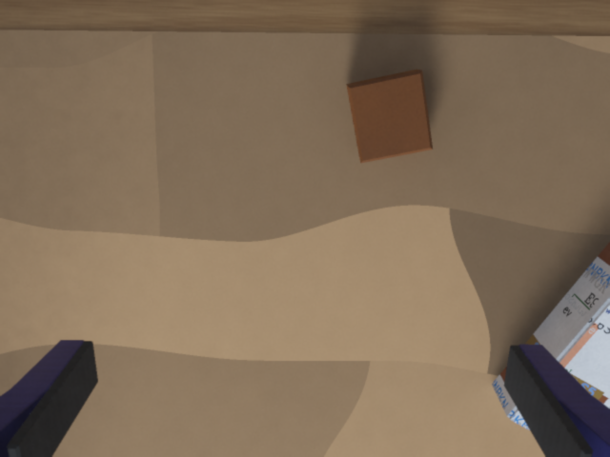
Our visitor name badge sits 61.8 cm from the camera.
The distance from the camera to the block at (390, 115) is 15 cm.
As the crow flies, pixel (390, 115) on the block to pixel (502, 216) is 5.2 cm.
